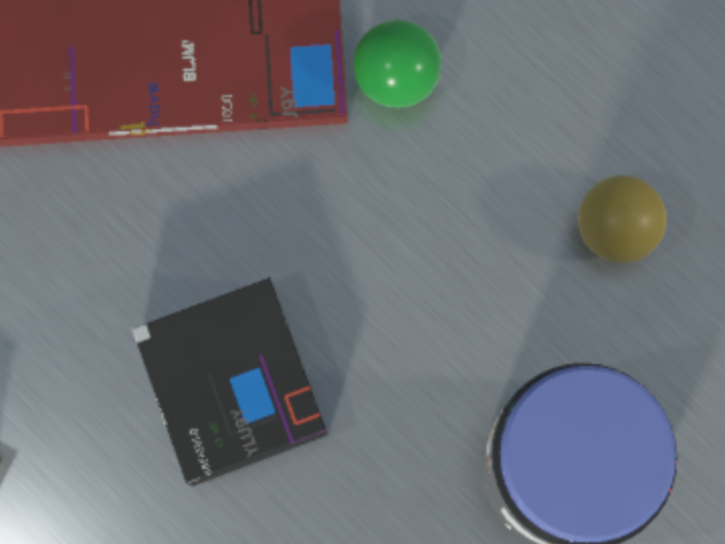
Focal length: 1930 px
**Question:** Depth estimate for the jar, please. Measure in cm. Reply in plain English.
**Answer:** I'd say 82.3 cm.

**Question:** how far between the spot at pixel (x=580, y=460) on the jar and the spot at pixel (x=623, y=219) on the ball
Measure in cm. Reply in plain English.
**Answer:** The distance is about 14.1 cm.

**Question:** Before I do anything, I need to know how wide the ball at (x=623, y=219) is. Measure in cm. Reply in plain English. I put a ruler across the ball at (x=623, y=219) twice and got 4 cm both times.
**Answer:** 4 cm

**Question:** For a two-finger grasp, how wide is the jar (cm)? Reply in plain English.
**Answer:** 8.6 cm wide.

